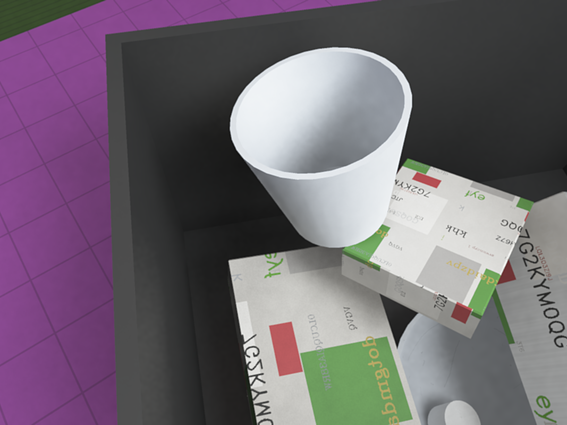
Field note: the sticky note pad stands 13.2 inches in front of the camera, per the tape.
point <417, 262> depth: 9.9 inches
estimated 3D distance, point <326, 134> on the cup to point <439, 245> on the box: 3.5 inches
